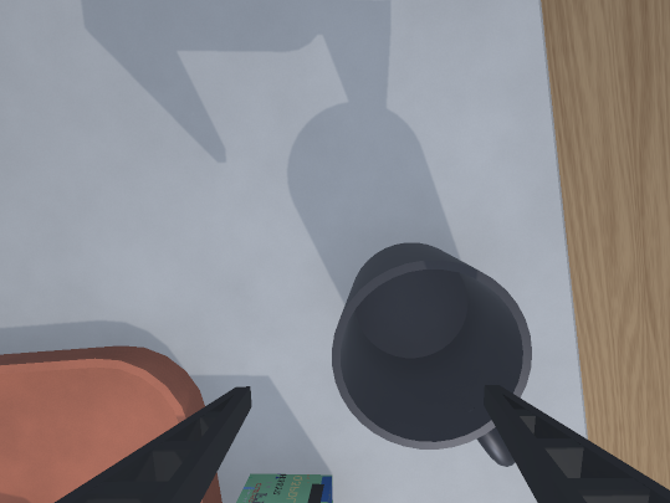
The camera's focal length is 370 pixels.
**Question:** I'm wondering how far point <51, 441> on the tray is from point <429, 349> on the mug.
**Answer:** 235 millimeters.

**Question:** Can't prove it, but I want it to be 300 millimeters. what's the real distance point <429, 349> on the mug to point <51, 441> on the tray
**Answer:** 235 millimeters.

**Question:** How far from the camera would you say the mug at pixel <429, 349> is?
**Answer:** 201 millimeters.

